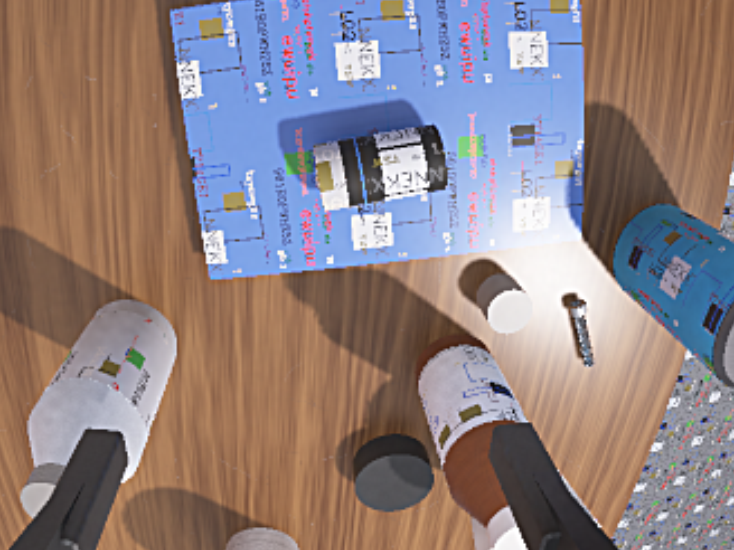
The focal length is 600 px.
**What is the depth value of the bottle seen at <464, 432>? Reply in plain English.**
Close to 29 cm.

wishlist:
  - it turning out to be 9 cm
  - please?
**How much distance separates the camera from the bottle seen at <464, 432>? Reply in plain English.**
About 29 cm.

